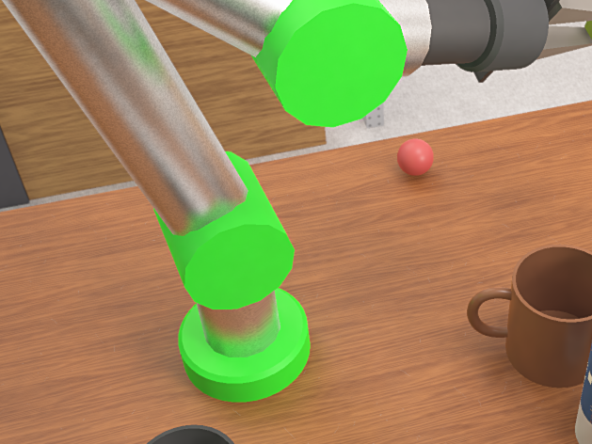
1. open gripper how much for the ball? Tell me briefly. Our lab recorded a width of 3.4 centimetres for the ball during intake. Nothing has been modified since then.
3.4 centimetres wide.
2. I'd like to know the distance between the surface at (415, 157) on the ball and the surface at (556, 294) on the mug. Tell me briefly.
It comes to 20.4 centimetres.
